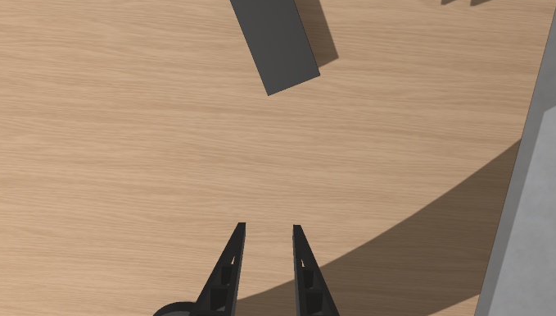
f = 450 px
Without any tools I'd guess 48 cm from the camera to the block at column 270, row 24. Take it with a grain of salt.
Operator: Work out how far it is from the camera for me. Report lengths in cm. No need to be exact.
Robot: The block at column 270, row 24 sits about 37 cm away.
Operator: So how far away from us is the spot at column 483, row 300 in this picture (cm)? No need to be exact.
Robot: It's about 149 cm away.
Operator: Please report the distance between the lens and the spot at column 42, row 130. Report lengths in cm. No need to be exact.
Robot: About 44 cm from the camera.
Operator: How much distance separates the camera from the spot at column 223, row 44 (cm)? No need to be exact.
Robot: About 41 cm.
